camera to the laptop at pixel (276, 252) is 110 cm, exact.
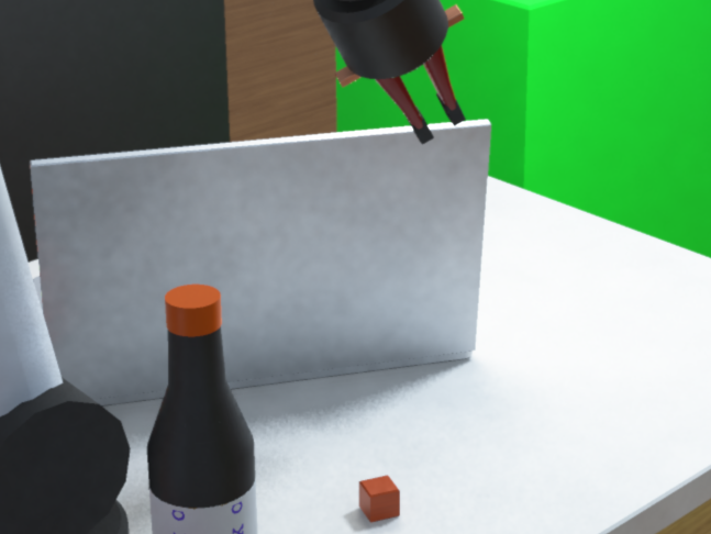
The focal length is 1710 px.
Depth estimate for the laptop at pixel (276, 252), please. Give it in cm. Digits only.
110
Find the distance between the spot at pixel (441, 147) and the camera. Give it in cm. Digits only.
108.7
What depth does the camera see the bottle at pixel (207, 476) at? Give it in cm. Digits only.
83.1
